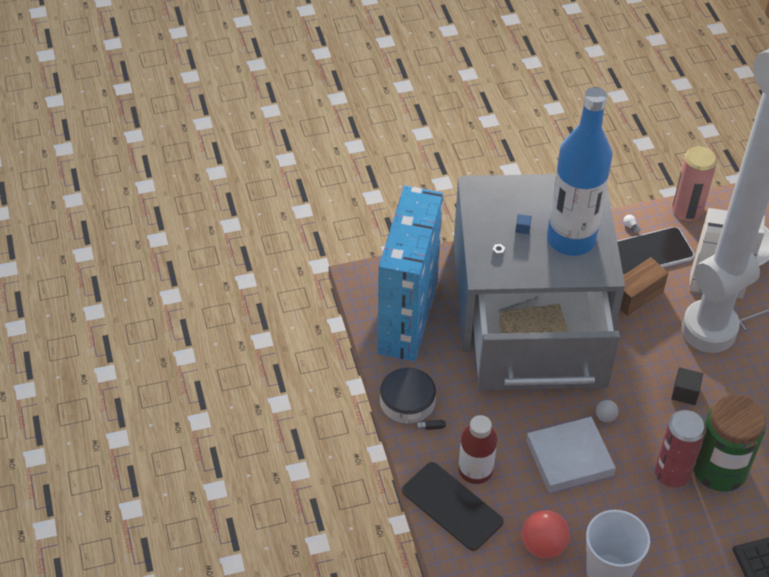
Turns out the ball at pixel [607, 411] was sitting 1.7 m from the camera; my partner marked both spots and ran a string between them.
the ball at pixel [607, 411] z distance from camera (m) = 1.7
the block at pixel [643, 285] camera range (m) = 1.8
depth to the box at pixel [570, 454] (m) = 1.67
